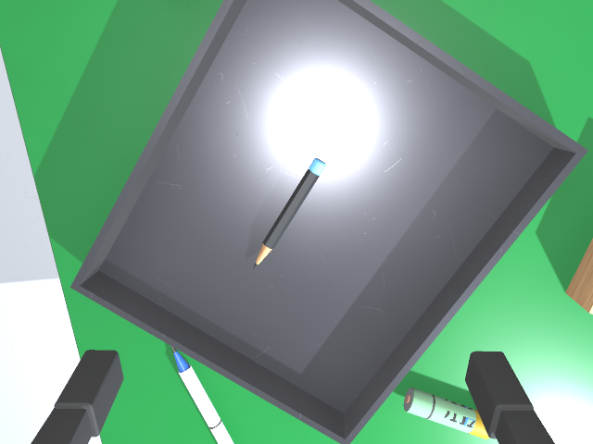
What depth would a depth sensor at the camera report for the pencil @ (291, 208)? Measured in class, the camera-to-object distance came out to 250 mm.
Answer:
I'll go with the given 250 mm.
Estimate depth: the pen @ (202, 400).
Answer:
The depth is 286 mm.
